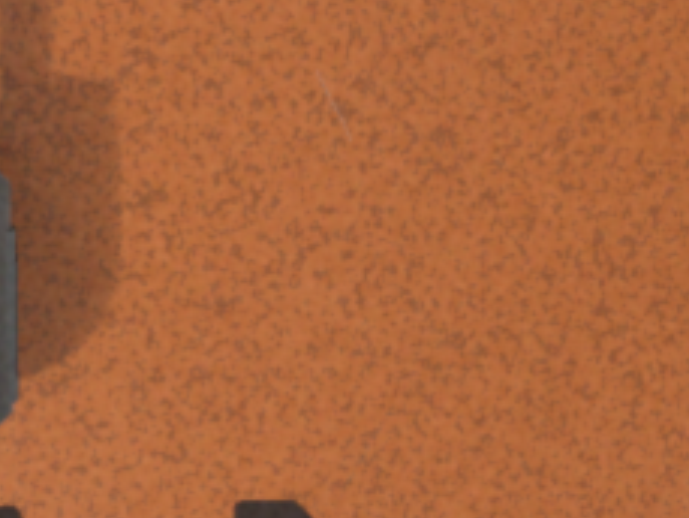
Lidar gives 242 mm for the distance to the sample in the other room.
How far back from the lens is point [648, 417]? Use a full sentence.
Along the camera's viewing axis, point [648, 417] is 269 mm out.
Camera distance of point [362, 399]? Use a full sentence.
Relative to the camera, point [362, 399] sits at a depth of 253 mm.
